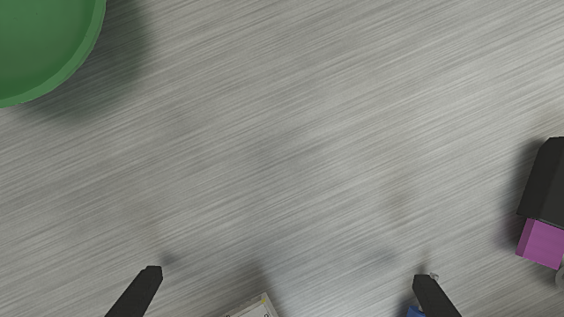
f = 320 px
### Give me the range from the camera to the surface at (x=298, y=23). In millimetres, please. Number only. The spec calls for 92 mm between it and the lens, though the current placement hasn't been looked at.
144

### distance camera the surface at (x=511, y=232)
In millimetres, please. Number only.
149

